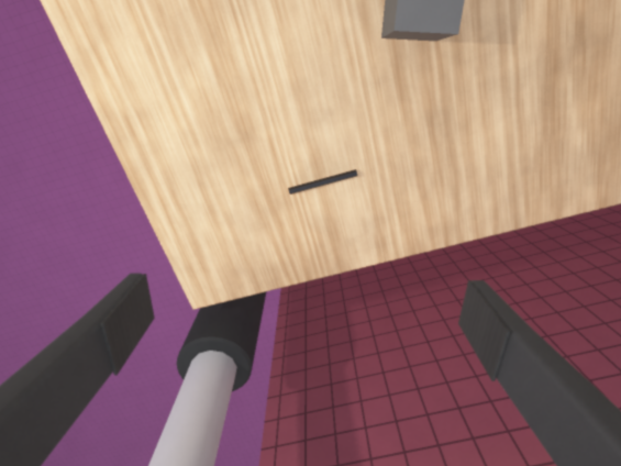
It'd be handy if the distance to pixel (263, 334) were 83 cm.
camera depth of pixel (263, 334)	135 cm
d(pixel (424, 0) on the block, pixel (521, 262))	68 cm
